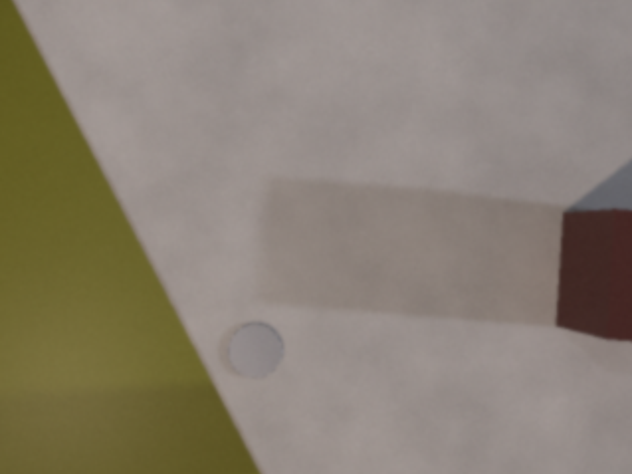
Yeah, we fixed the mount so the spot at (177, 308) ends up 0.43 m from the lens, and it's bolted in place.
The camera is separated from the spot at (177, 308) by 0.43 m.
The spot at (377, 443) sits 0.438 m from the camera.
